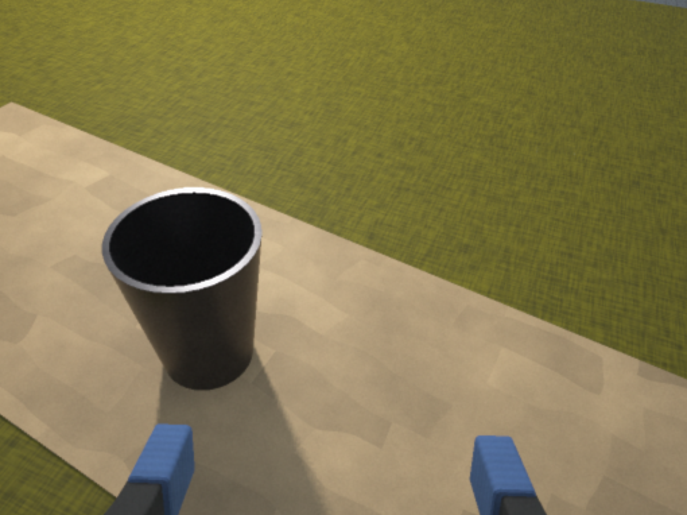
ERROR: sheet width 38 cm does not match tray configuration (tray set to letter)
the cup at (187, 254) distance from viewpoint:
28.6 cm
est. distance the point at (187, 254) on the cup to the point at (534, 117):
34.9 cm
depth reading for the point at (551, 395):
29.1 cm
